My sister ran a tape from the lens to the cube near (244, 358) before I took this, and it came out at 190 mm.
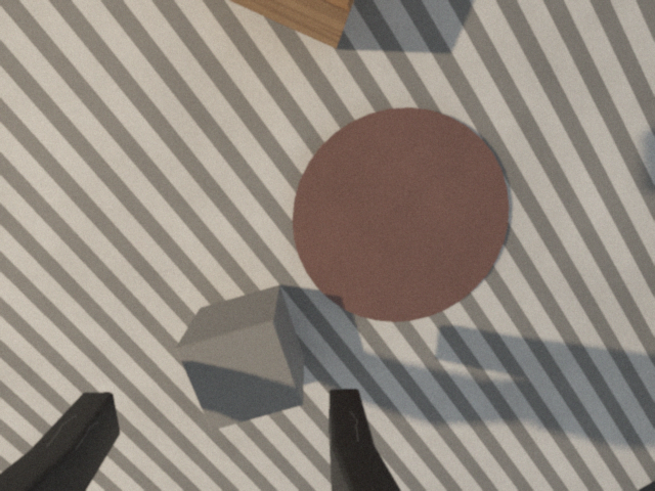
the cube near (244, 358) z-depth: 190 mm.
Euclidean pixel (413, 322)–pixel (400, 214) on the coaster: 66 mm.
